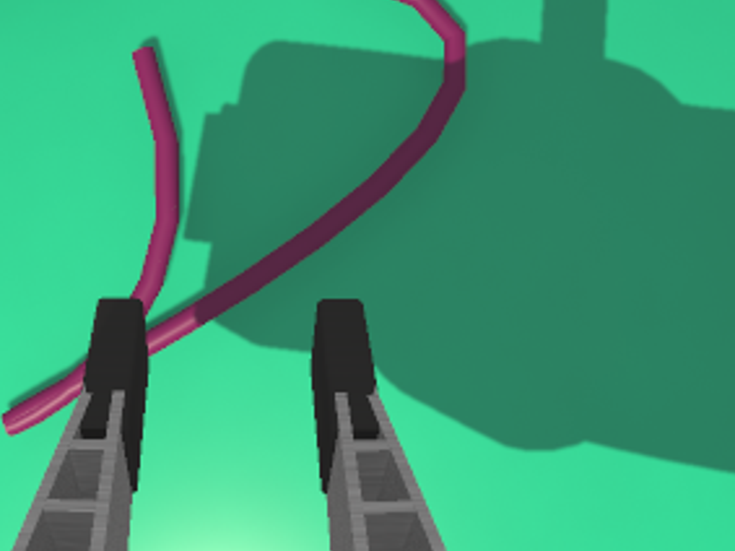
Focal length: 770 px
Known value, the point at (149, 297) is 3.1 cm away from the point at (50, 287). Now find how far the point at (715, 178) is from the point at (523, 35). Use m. 0.068
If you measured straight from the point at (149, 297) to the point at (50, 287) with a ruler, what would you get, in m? 0.031
